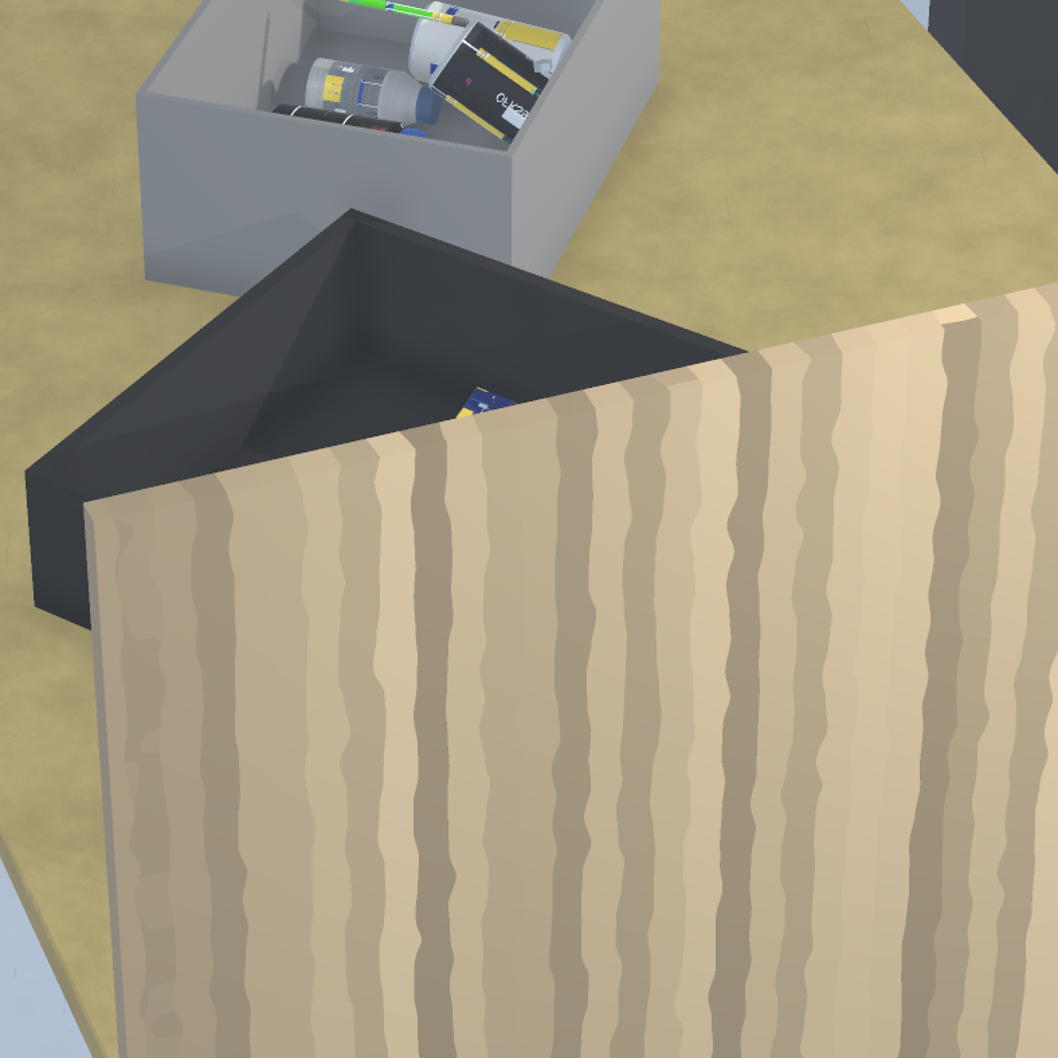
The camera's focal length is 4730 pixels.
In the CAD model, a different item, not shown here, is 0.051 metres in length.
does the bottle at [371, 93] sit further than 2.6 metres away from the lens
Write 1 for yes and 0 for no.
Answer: 1
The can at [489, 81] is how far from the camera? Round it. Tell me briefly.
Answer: Roughly 3.8 metres.
